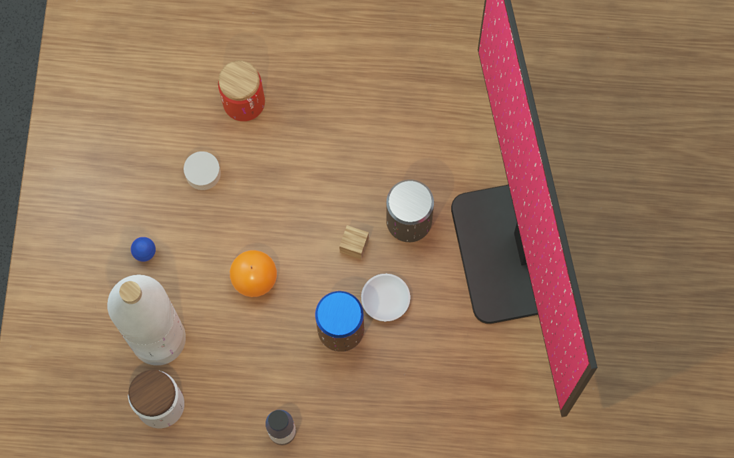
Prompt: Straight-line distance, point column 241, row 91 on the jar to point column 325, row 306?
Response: 0.38 metres

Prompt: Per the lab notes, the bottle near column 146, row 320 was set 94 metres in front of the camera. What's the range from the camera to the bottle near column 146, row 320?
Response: About 2.41 metres, going by the photo. Is 94 metres a typo?

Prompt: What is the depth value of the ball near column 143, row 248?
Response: 2.66 metres

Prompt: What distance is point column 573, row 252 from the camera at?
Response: 2.7 metres

